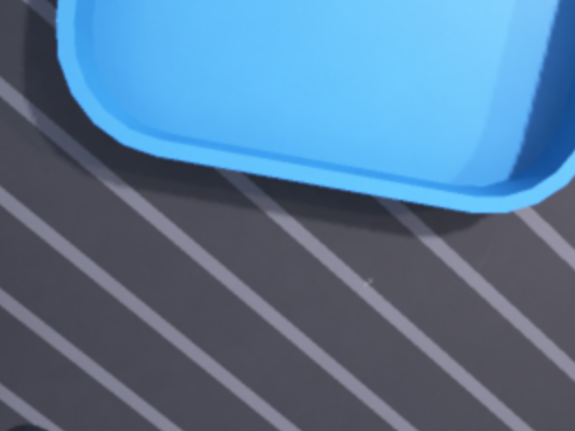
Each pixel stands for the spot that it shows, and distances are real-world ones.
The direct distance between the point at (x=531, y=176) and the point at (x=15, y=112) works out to 230 mm.
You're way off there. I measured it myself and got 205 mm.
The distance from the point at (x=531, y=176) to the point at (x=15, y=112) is 205 mm.
